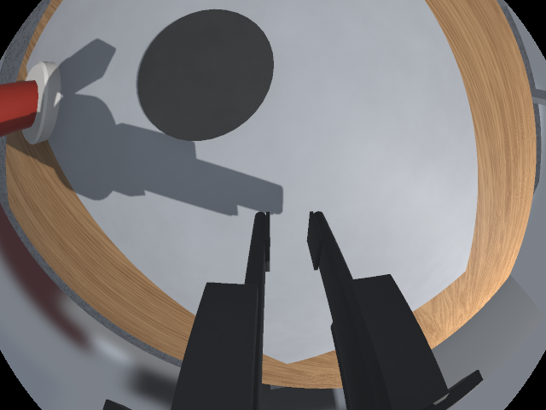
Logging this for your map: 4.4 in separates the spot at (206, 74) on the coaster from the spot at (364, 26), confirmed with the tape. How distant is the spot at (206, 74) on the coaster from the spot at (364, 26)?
4.4 in
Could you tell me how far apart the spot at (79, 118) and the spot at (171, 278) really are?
7 in
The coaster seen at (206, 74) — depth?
3.6 in
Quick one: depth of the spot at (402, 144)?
4.6 in
